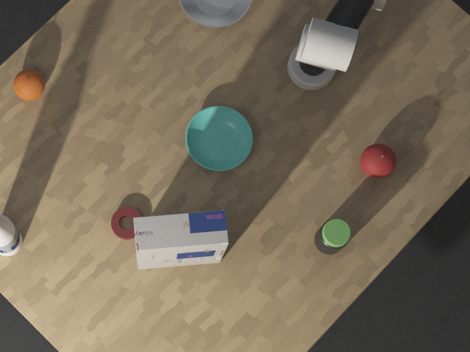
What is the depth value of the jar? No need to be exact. About 196 centimetres
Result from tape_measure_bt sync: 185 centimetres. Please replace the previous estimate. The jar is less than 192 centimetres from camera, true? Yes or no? Yes
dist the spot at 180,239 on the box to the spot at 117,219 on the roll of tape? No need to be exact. About 25 centimetres
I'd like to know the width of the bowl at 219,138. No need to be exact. About 13 centimetres
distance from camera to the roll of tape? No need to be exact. About 193 centimetres
